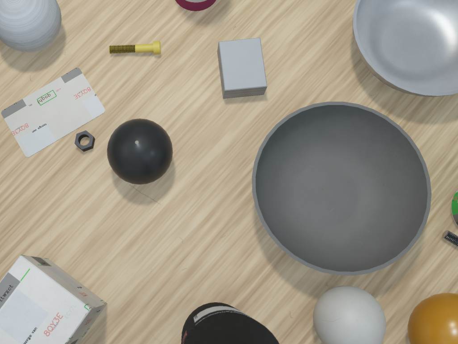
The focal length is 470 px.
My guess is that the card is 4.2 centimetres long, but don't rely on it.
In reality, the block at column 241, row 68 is 4 centimetres wide.
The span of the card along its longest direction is 8.5 centimetres.
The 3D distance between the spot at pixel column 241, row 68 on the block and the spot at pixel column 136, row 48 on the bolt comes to 10.1 centimetres.
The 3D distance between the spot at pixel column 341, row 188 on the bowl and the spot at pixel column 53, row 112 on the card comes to 27.5 centimetres.
